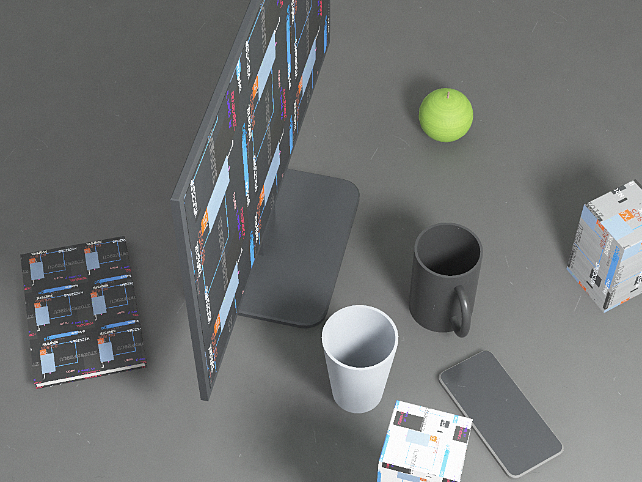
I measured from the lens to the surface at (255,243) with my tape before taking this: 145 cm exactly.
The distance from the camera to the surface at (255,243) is 145 cm.
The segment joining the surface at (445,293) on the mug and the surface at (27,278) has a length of 51.6 cm.
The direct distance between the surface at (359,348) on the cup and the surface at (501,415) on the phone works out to 18.1 cm.
